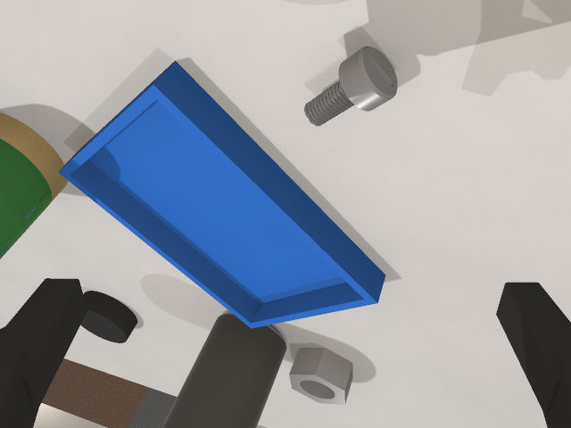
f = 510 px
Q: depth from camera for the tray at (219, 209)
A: 262mm
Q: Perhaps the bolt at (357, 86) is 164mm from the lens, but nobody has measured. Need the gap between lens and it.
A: 162mm
